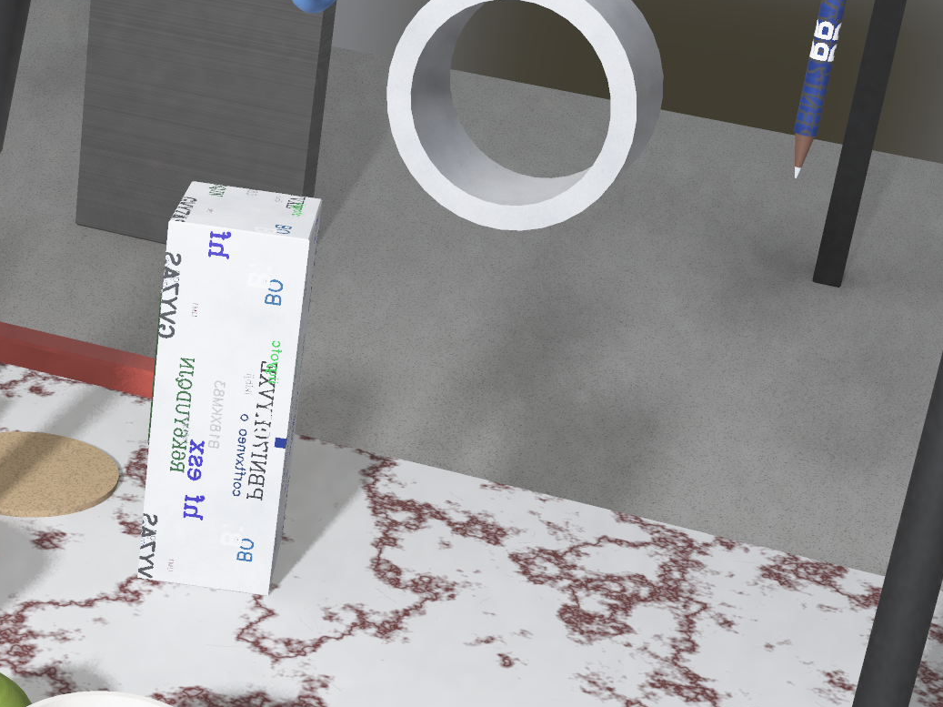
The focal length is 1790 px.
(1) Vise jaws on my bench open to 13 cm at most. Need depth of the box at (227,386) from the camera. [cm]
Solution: around 89.9 cm
